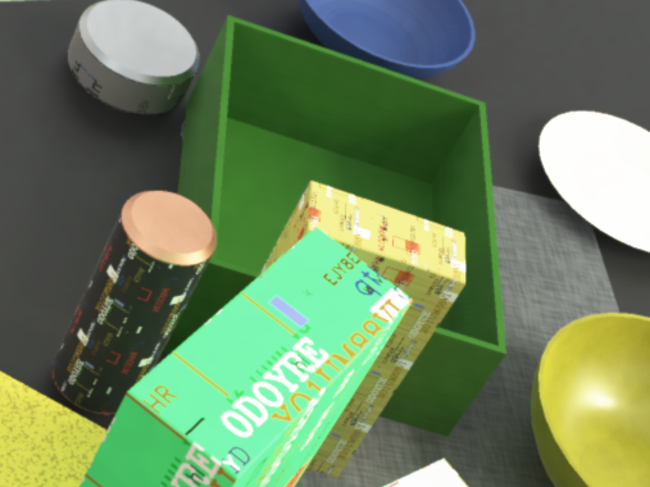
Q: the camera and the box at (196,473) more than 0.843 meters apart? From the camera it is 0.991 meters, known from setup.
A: Yep.
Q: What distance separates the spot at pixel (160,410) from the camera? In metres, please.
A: That's 0.988 meters.
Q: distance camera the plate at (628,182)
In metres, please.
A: It's 1.817 meters away.
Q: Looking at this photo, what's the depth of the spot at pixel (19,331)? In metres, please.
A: Depth: 1.367 meters.
